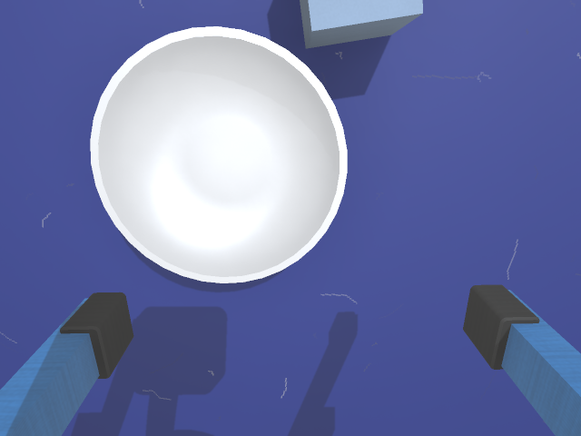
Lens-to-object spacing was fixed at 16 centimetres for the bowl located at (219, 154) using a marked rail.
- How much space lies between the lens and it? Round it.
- 16 centimetres
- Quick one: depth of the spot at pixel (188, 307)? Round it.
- 19 centimetres
